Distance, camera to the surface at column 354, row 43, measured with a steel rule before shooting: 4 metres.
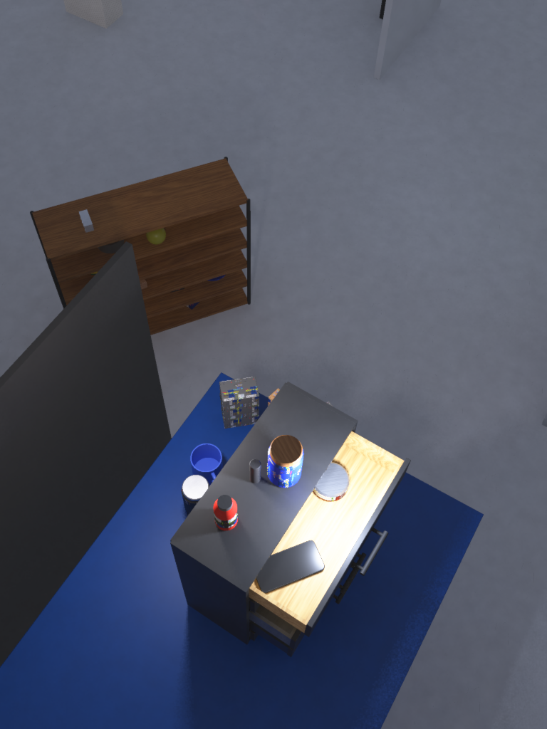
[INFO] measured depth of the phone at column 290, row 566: 1.45 metres
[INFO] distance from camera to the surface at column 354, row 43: 4 metres
